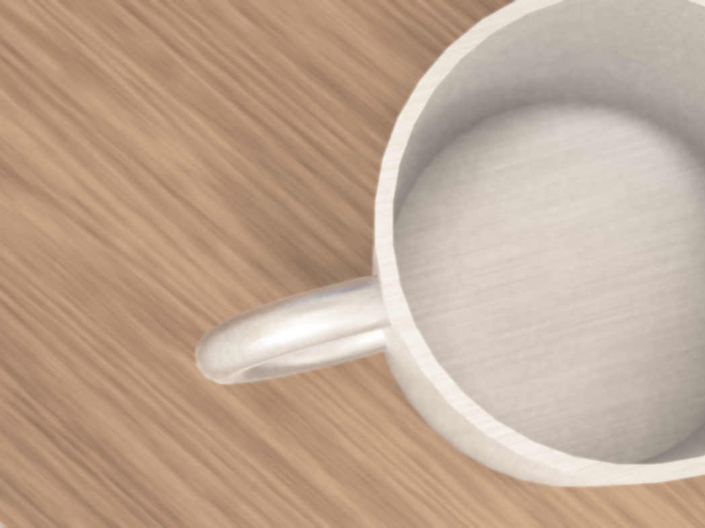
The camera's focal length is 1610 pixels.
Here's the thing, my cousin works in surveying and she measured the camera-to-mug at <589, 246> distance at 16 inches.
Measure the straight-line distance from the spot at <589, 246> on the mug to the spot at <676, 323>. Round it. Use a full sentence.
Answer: The vector from the spot at <589, 246> on the mug to the spot at <676, 323> has a length of 1 inch.
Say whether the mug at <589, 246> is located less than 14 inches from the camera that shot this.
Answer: Nope
